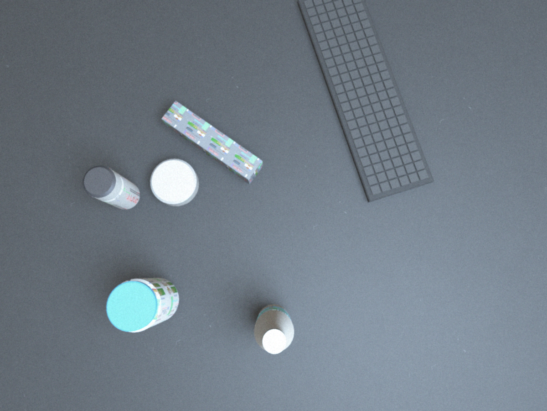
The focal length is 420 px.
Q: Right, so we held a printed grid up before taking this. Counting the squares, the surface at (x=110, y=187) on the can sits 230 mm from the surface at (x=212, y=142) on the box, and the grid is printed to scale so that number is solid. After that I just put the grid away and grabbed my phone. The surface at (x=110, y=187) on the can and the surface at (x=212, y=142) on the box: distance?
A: 230 mm
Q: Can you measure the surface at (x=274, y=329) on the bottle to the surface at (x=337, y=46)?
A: 654 mm
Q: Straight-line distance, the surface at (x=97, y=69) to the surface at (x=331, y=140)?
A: 556 mm
